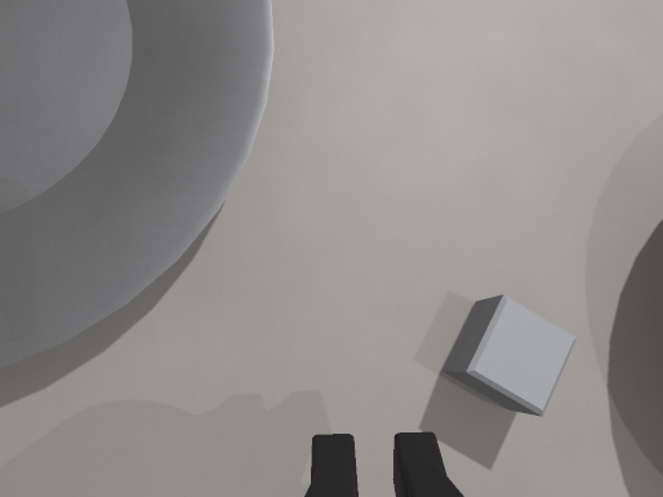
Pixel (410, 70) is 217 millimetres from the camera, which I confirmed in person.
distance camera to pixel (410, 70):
217 millimetres
